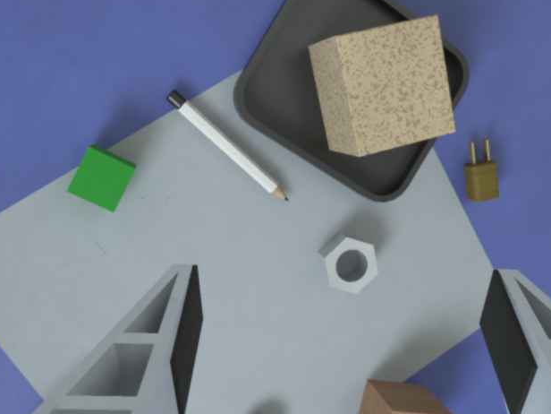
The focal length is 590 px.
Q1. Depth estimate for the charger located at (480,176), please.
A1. 0.445 m

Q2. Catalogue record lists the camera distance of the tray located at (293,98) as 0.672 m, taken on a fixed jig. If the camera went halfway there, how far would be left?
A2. 0.336 m

